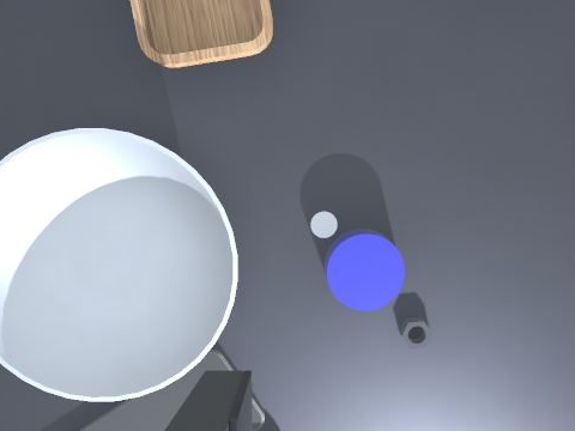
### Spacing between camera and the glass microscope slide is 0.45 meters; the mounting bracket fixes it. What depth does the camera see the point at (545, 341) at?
Around 0.466 meters.

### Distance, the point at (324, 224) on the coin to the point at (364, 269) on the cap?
Around 0.044 meters.

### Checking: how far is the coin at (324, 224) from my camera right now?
Around 0.452 meters.

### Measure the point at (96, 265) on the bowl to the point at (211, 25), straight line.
Around 0.181 meters.

